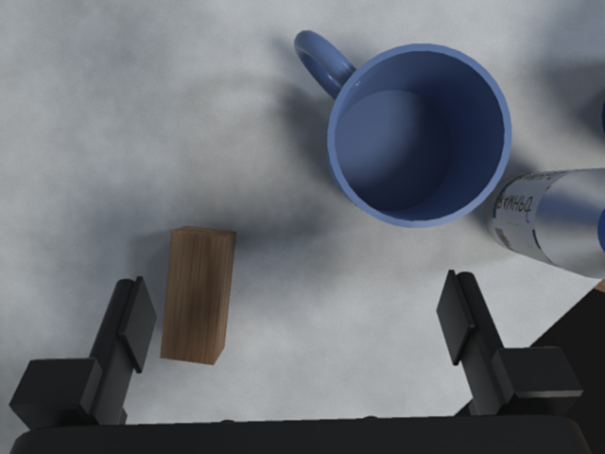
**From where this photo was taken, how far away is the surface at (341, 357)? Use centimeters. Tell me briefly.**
The surface at (341, 357) sits 28.1 centimeters from the camera.

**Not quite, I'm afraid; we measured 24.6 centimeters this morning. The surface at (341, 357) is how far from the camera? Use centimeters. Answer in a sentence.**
The distance between the lens and the surface at (341, 357) is 24.6 centimeters.

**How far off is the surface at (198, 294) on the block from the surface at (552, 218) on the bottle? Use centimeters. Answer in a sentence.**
Measured in 3D, the distance from the surface at (552, 218) on the bottle to the surface at (198, 294) on the block is 15.7 centimeters.

